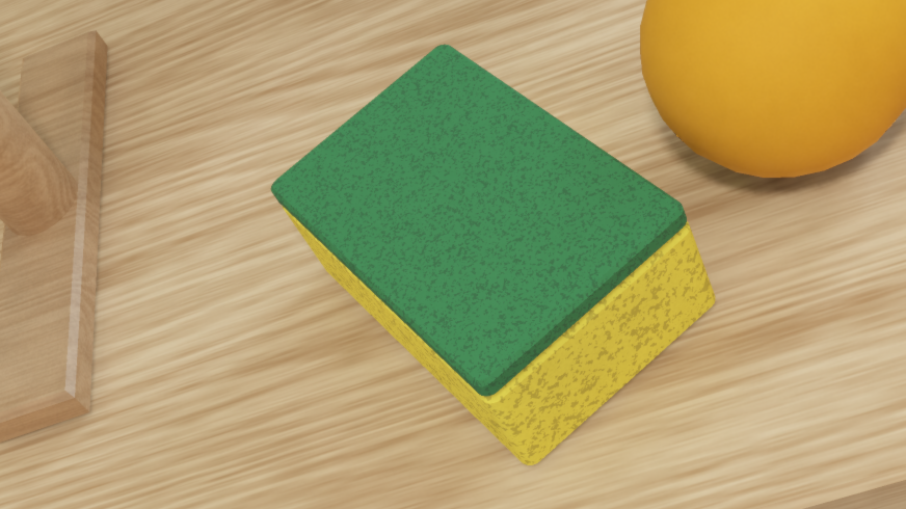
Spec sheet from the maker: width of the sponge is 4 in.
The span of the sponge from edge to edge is 4 in.
